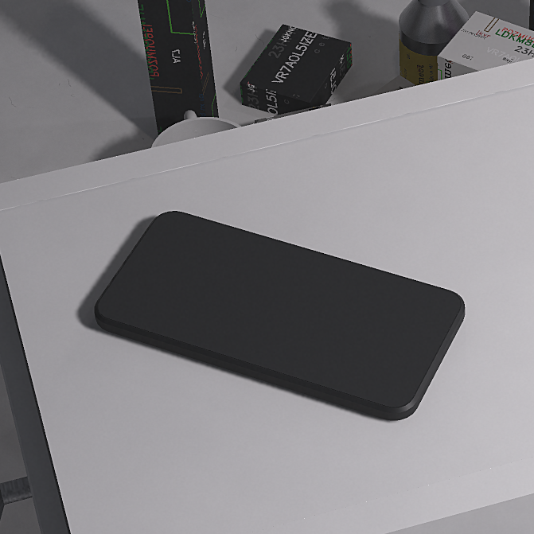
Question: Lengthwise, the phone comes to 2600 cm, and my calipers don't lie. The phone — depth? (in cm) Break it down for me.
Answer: 2600 cm can't be right, so I'll go by the picture.
True size ≈ 15.4 cm
Edges: (124, 262), (440, 362)
Size in the image = sqrt((440 - 124)^2 + (362 - 262)^2) = 331 px
Focal length ≈ 1940 px
Distance from the camera = focal length * true size / size in the image = 1940 * 15.4 / 331 = 90.3 cm
